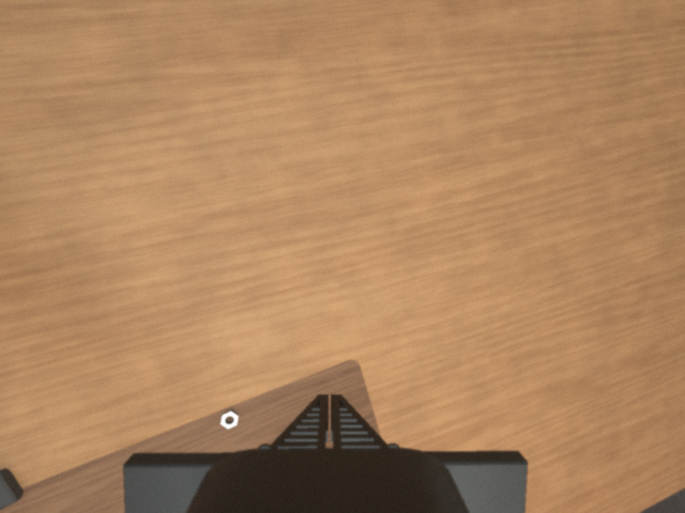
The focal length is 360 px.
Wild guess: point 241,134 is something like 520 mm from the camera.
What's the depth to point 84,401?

About 360 mm.

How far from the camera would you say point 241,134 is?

About 381 mm.

